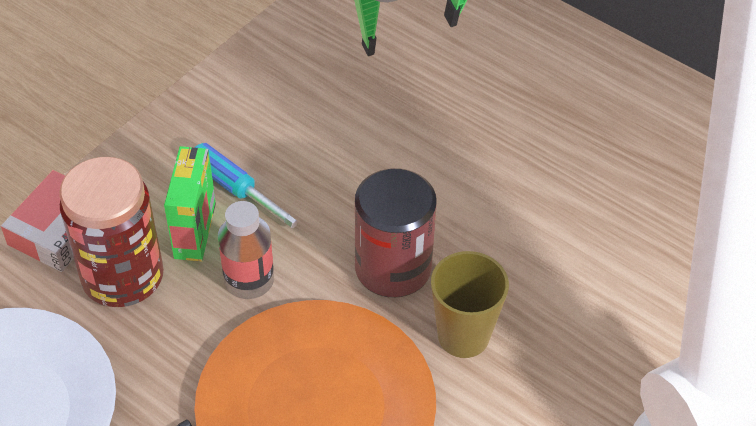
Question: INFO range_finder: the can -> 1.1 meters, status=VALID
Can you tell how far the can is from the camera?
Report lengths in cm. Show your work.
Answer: Depth ≈ 110.0 cm (given)
No estimate is needed, so the answer is 110.0 cm.
